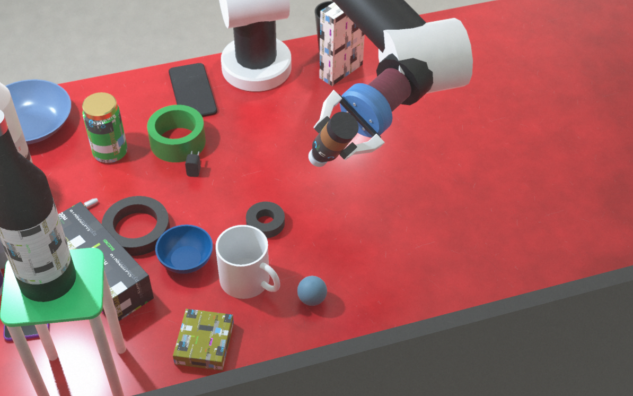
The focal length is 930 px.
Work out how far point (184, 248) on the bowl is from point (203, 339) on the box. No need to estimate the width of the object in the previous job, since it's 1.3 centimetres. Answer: Approx. 20.3 centimetres.
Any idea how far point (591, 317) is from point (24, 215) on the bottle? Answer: Approx. 70.5 centimetres.
